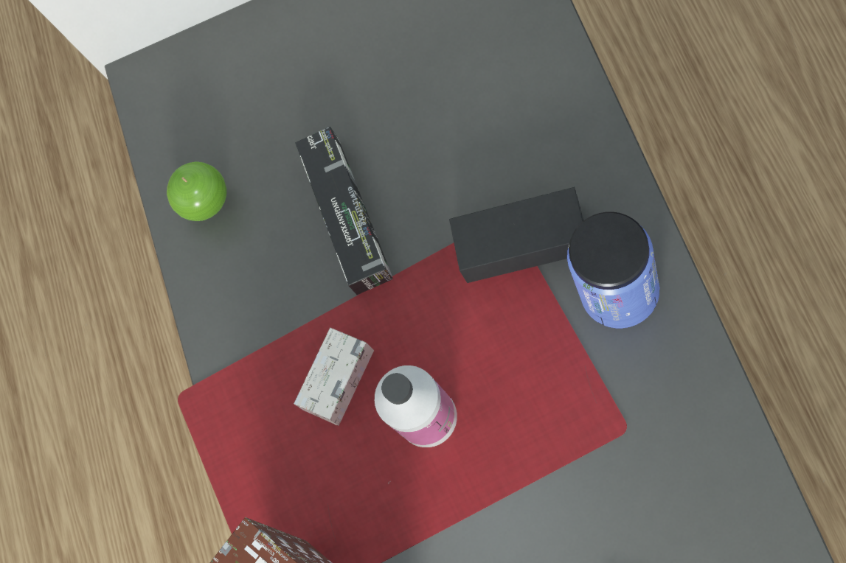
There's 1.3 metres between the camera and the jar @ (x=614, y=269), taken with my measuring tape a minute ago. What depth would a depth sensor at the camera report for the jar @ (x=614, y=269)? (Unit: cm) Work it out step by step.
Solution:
Distance from the camera ≈ 130.0 cm (given)
There's nothing to calculate: the depth is 130.0 cm.
